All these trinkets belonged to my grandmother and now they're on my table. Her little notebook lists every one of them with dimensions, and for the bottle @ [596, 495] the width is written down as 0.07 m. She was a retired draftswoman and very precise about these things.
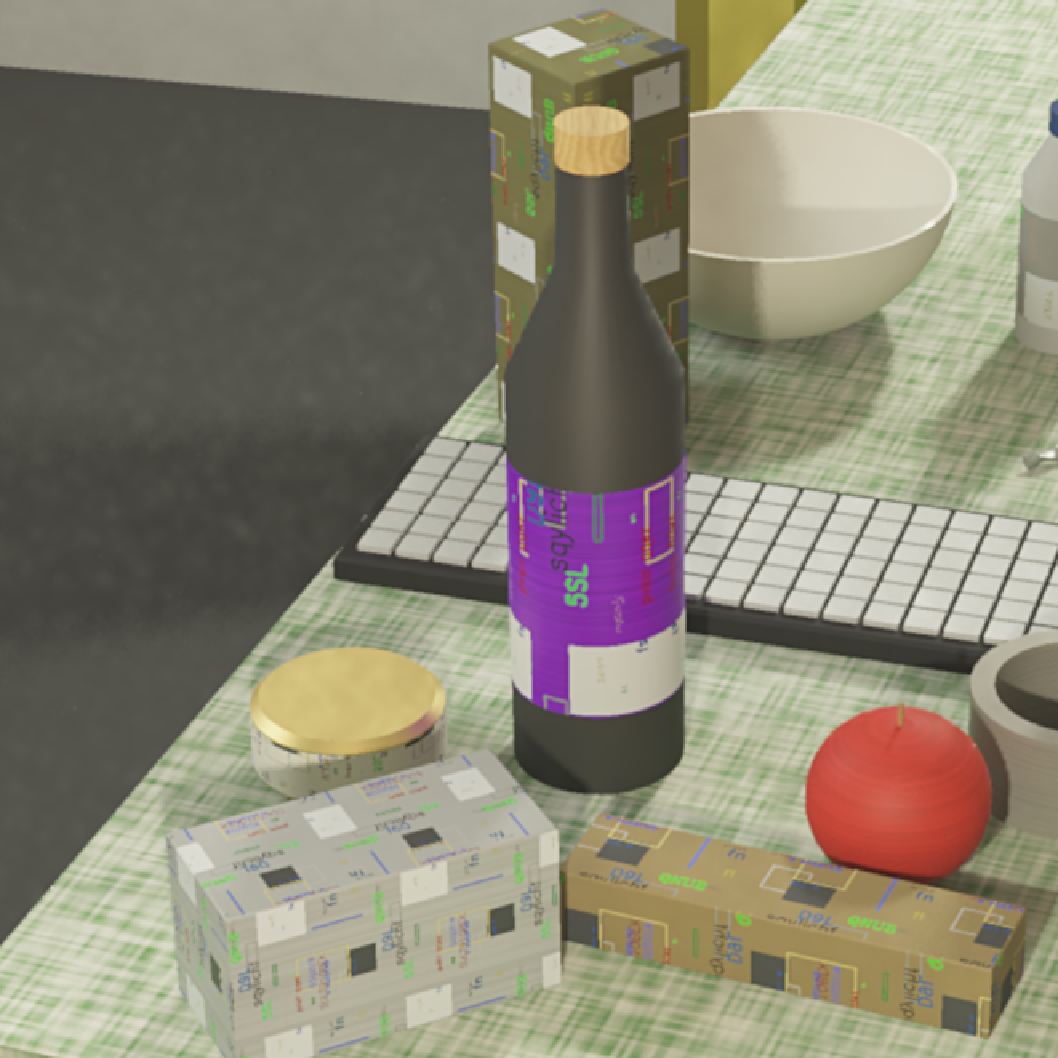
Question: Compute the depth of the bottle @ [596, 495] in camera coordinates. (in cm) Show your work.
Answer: True span ≈ 7.0 cm (from the question)
Edge pixels: (506, 450), (684, 450)
Span in the image = 684 − 506 = 178 px
Focal length ≈ 3850 px
Depth = focal length × true span ÷ span in the image = 3850 × 7.0 ÷ 178 = 151.4 cm
